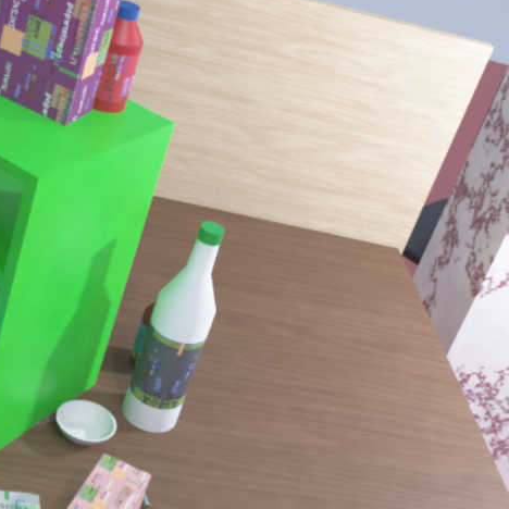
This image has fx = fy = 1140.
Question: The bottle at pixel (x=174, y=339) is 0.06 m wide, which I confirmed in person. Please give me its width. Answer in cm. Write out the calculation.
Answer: True size = 6.0 cm (as stated)
No estimate is needed, so the answer is 6.0 cm.
